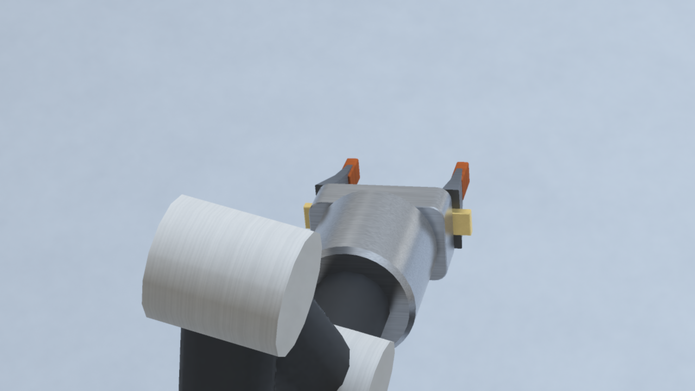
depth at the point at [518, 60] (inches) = 66.1
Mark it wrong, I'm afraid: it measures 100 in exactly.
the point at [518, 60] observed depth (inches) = 100
